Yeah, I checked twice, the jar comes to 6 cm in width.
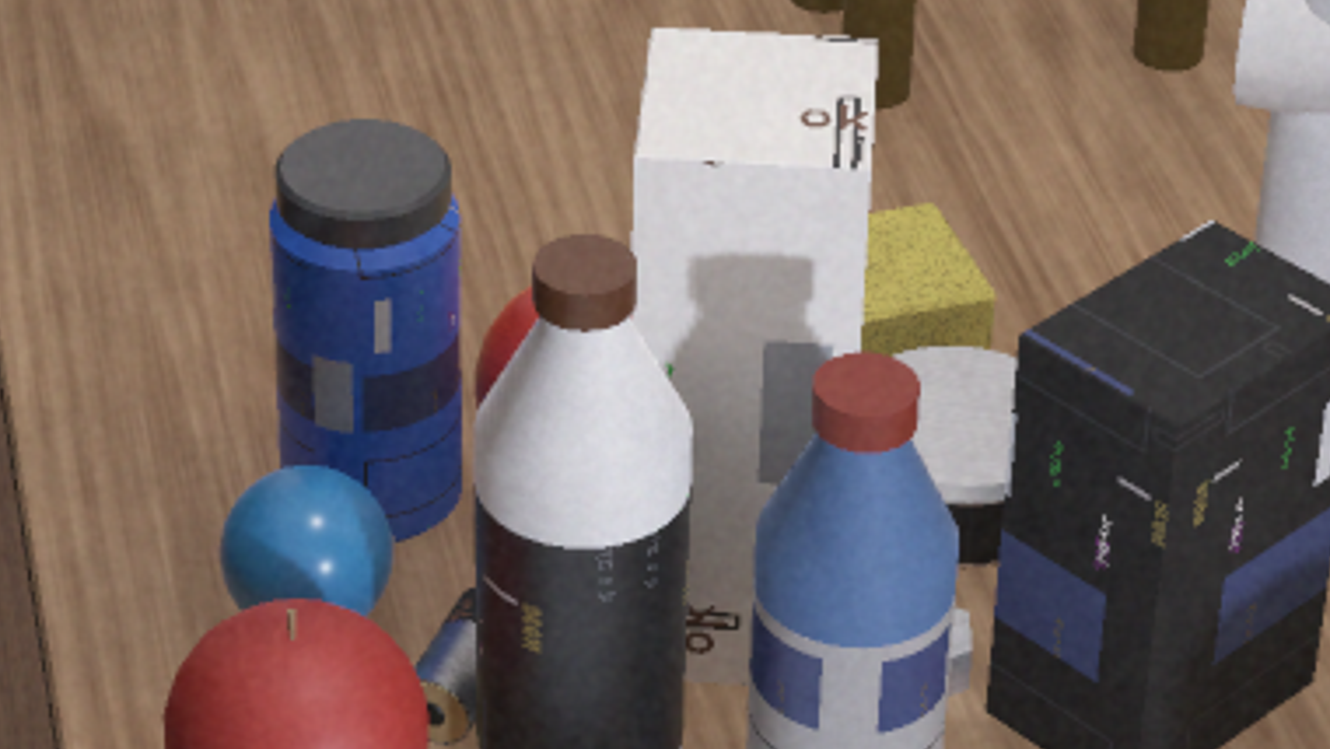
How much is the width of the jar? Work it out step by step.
Real span ≈ 6.0 cm, as given
So the width is 6.0 cm.
